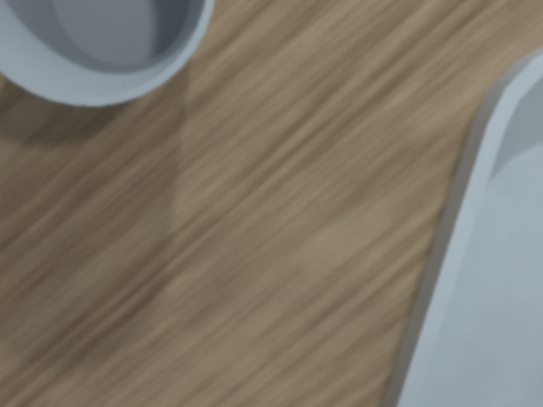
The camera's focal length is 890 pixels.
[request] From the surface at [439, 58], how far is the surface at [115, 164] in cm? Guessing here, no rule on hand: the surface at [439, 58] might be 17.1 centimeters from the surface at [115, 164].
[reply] 14.9
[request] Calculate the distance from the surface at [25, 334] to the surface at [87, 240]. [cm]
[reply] 5.3
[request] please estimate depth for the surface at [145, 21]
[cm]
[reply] 39
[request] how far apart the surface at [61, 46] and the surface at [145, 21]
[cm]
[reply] 3.7
